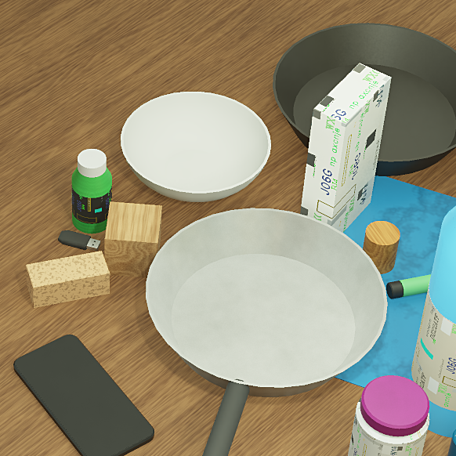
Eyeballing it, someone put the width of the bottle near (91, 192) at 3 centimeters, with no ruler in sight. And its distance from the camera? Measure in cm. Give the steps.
Actual size ≈ 4.1 cm
Opposite edges: (72, 191), (111, 191)
Apparent size = 111 − 72 = 39 px
Focal length ≈ 1650 px
Depth = focal length × actual size / apparent size = 1650 × 4.1 / 39 = 173.5 cm
